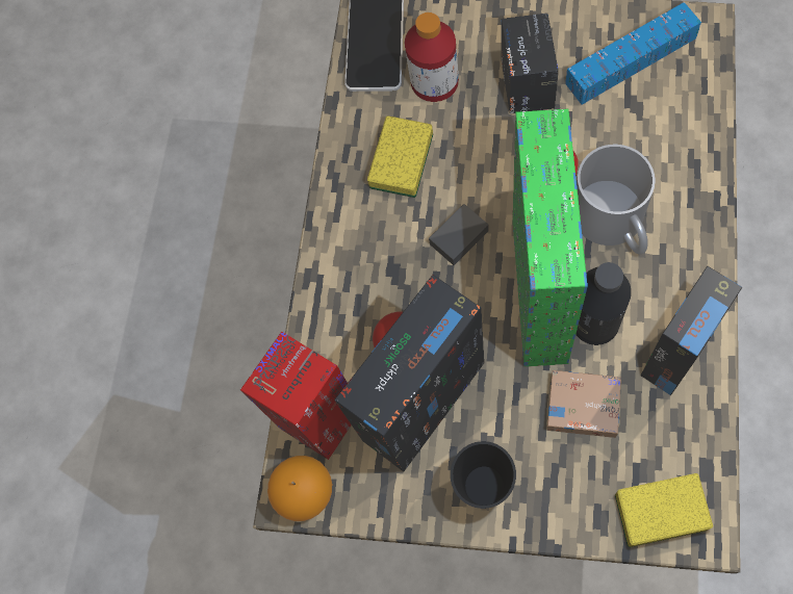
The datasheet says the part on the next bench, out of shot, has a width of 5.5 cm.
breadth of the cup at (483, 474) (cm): 7.1
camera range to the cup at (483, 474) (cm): 115.2
